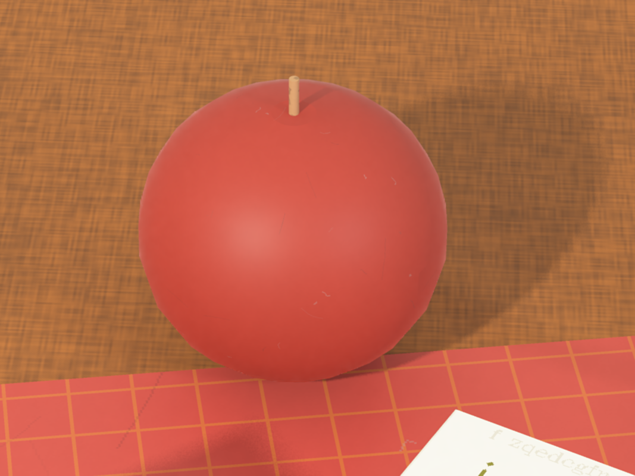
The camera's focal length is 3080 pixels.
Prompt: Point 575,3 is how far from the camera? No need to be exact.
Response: 94 cm.

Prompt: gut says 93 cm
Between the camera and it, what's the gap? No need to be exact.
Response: 94 cm.

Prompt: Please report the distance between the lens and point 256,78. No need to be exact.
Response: 91 cm.

